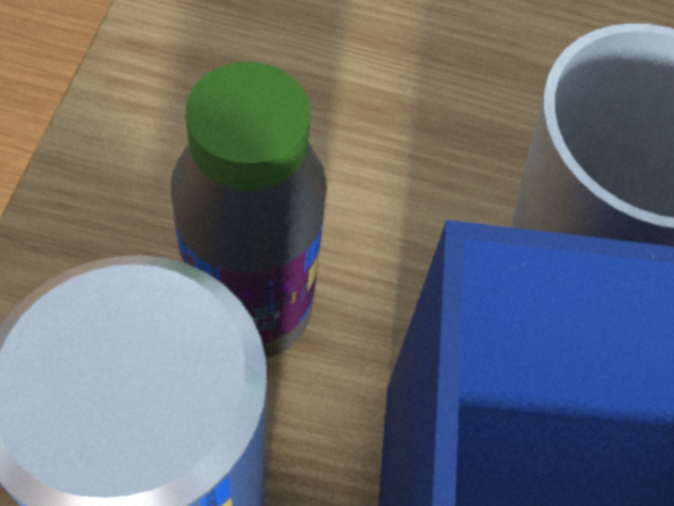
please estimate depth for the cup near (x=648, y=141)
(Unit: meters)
0.309

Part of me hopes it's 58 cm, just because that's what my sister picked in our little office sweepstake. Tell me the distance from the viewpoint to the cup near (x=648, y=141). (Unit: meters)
0.309

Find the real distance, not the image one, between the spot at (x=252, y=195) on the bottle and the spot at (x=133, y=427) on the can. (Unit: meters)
0.078

